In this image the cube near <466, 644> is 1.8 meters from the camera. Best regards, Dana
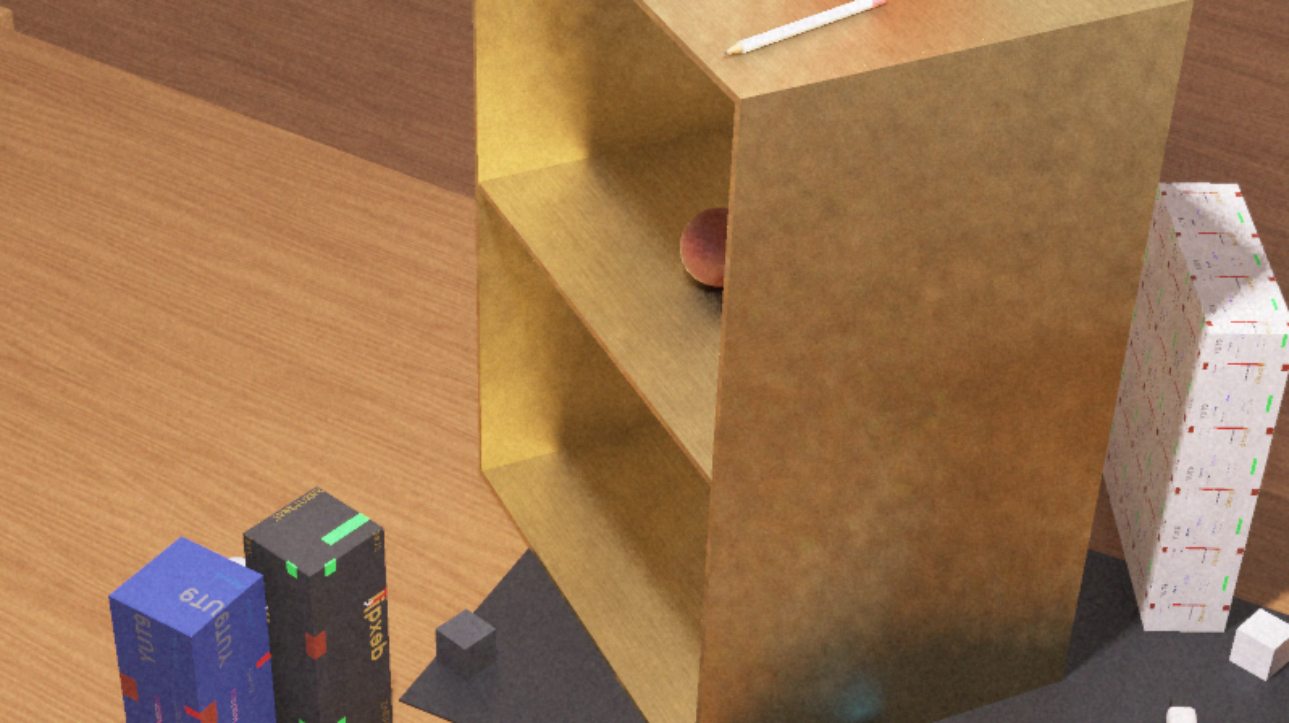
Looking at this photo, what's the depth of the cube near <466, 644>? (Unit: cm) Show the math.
Depth ≈ 180.0 cm (your figure)
No estimate is needed, so the answer is 180.0 cm.
